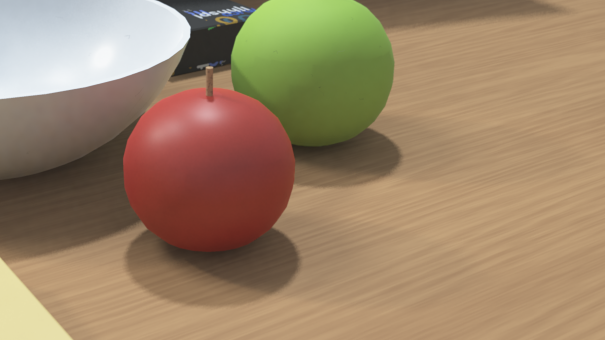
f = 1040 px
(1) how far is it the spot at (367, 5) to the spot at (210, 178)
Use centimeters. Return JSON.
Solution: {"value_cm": 38.7}
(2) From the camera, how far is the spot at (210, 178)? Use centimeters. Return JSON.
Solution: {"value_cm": 34.6}
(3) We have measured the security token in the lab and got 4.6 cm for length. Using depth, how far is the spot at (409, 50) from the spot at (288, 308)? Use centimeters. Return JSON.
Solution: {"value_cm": 30.3}
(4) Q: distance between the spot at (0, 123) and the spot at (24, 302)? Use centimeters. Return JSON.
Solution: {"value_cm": 10.7}
